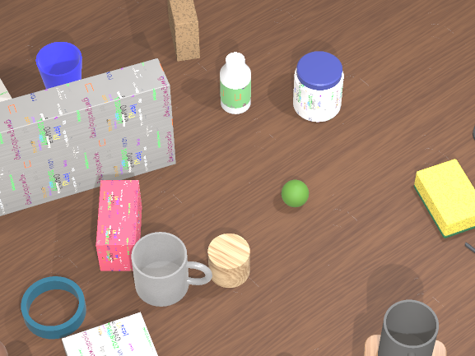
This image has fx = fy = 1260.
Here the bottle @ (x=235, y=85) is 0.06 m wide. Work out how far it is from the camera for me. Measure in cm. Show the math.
Actual size ~ 6.0 cm (your figure)
Endpoints: (220, 83), (250, 83)
Apparent size = 250 - 220 = 30 px
Distance = focal length * actual size / apparent size = 1260 * 6.0 / 30 = 252.0 cm
